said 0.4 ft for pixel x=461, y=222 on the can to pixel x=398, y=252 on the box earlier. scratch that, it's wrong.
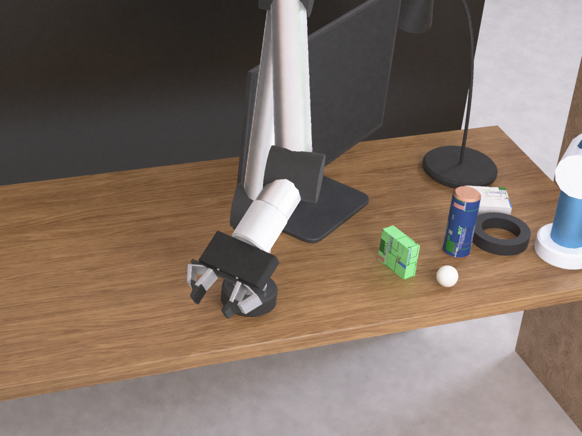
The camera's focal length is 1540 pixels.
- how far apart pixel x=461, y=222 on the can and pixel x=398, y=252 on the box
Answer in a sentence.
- The segment joining pixel x=461, y=222 on the can and pixel x=398, y=252 on the box has a length of 0.5 ft.
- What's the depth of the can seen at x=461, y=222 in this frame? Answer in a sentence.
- The can seen at x=461, y=222 sits 9.4 ft from the camera.
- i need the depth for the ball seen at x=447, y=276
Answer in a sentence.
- The depth of the ball seen at x=447, y=276 is 9.2 ft.
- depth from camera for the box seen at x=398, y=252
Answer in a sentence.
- The range from the camera to the box seen at x=398, y=252 is 9.3 ft.
